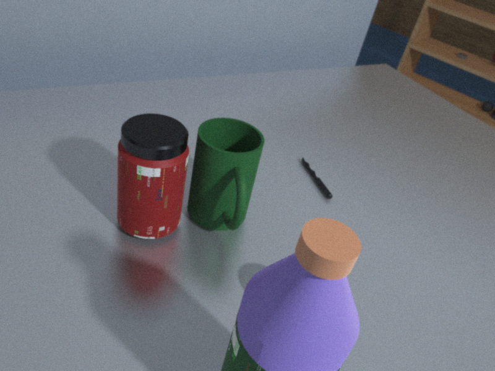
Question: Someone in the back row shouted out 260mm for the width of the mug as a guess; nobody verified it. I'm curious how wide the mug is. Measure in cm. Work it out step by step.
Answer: Distance: about 44.4 cm
Edges: (193, 166), (253, 181)
Span in the image = sqrt((253 - 193)^2 + (181 - 166)^2) = 62 px
Focal length: about 440 px
Actual span = distance * span in the image / focal length = 44.4 * 62 / 440 = 6.3 cm
